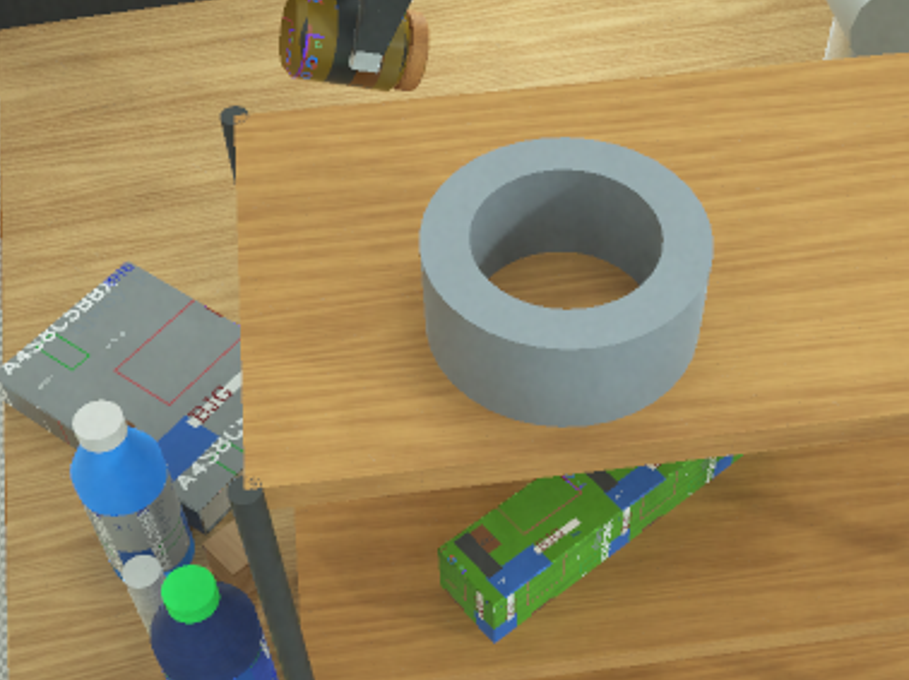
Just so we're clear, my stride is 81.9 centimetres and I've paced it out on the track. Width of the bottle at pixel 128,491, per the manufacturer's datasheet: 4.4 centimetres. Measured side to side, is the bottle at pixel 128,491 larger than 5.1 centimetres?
No
